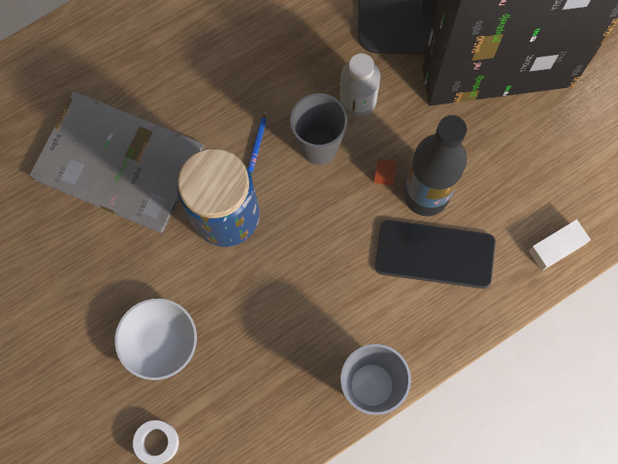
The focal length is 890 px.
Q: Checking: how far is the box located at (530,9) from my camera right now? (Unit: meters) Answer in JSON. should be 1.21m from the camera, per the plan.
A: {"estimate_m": 0.944}
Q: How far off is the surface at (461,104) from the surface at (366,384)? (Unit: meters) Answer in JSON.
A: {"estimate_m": 0.389}
